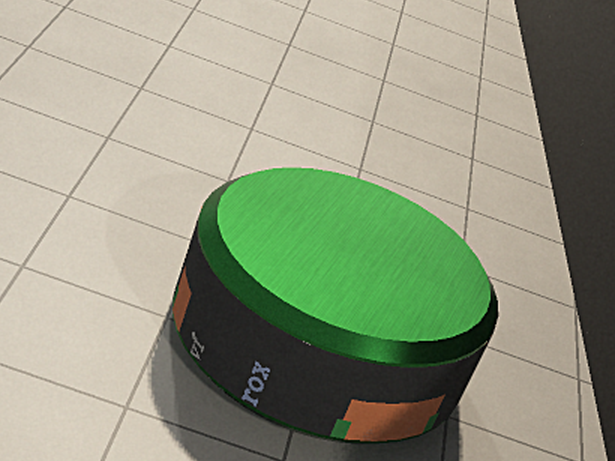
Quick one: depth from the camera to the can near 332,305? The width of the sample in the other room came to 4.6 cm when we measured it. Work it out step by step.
Physical size ≈ 8.1 cm
Opposite edges: (184, 257), (480, 356)
Apparent size = √((480 - 184)² + (356 - 257)²) = 312 px
Focal length ≈ 1300 px
Depth = focal length · physical size / apparent size = 1300 · 8.1 / 312 = 33.8 cm
